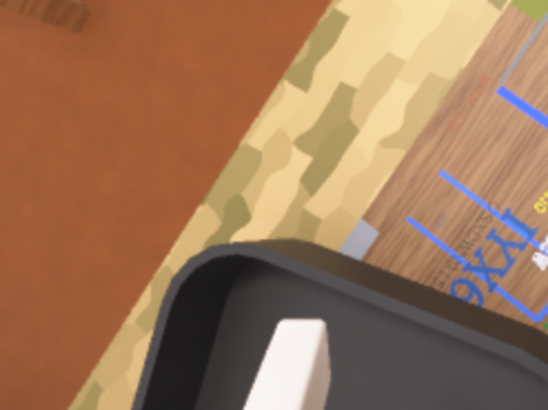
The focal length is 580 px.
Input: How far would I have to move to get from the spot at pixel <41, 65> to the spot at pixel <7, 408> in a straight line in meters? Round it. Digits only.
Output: 0.83
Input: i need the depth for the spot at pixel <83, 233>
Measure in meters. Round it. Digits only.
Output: 1.54
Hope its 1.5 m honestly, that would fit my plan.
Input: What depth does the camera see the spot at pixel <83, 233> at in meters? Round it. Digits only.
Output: 1.54
